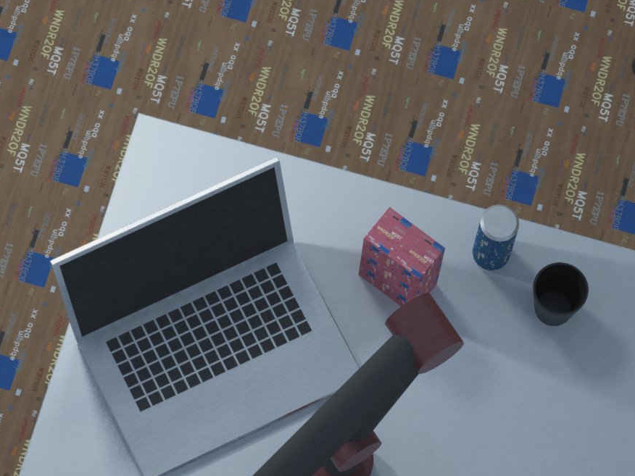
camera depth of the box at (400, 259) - 357 cm
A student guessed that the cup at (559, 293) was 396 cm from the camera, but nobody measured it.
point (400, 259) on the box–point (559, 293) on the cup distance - 28 cm
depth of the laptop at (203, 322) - 369 cm
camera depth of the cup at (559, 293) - 373 cm
